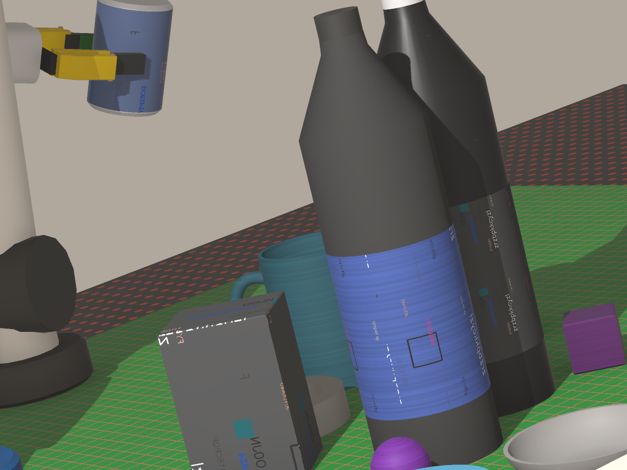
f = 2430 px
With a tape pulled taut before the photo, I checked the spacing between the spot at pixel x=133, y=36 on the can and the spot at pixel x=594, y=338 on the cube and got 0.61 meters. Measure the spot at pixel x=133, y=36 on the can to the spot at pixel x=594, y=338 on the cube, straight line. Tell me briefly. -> It's 0.61 meters, as stated.
